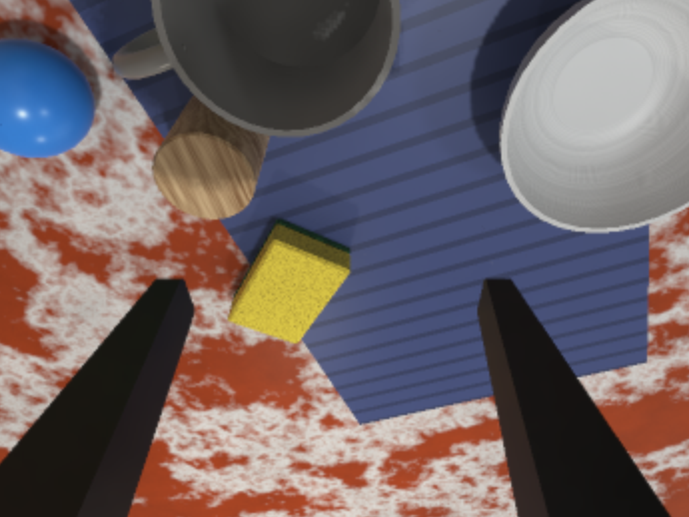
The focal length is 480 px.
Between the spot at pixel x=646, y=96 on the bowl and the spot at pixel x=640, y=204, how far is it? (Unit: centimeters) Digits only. 6
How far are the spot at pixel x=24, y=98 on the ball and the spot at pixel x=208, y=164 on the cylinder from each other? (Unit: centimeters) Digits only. 8.5
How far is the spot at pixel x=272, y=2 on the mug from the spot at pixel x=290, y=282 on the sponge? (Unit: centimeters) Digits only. 16.8
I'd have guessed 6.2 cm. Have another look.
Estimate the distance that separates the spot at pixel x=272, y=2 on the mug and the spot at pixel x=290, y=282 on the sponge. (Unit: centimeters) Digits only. 16.8
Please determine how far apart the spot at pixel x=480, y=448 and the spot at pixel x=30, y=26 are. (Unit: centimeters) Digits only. 52.1
